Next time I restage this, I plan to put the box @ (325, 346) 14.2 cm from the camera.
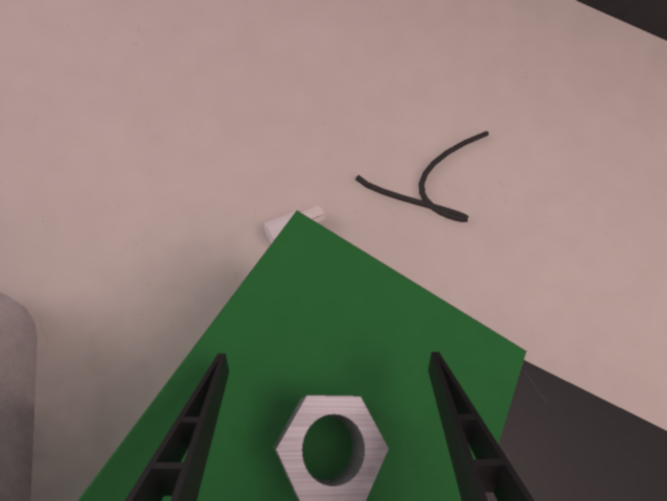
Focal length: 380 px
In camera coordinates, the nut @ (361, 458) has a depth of 12.8 cm.
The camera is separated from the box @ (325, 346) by 15.5 cm.
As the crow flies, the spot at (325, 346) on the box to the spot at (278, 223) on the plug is 13.2 cm.
